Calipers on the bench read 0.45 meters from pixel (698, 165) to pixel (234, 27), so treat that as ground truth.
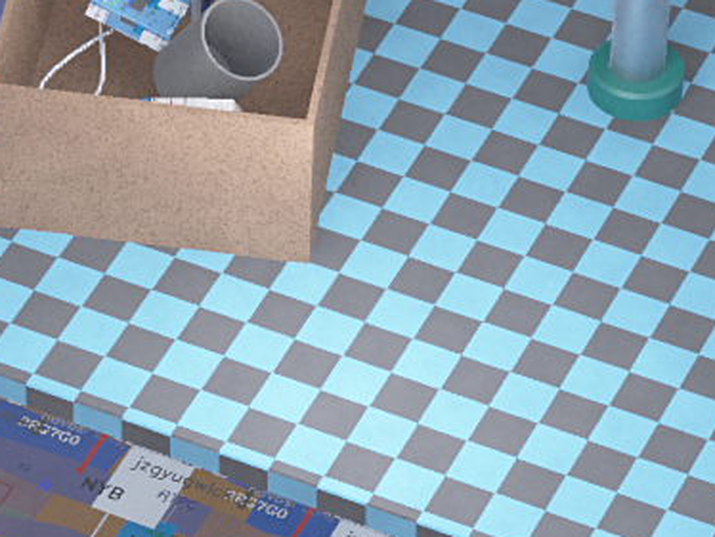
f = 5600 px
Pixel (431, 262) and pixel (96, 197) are 0.31 meters apart.
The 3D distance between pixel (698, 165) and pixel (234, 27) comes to 0.45 meters.
